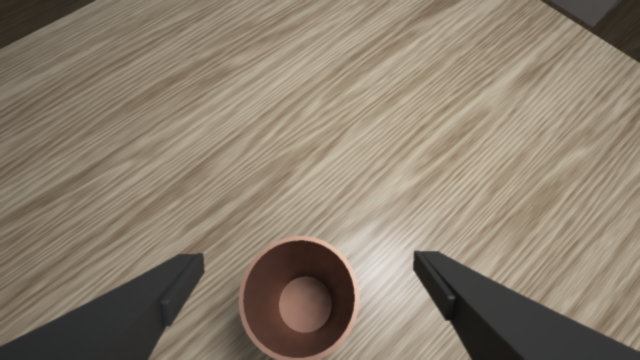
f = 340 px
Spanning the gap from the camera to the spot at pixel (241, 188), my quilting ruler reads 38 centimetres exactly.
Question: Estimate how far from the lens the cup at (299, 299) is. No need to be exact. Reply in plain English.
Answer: The depth is 33 centimetres.

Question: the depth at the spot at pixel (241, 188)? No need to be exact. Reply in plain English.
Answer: It's 38 centimetres, as stated.

